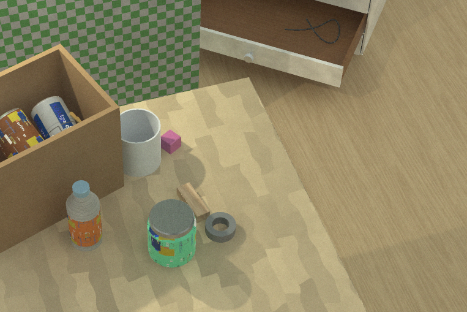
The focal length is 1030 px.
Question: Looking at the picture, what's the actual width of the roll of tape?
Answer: 6 cm

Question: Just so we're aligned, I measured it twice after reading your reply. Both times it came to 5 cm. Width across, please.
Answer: 5 cm

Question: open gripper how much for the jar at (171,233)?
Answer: 8 cm

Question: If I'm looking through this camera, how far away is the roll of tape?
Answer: 174 cm

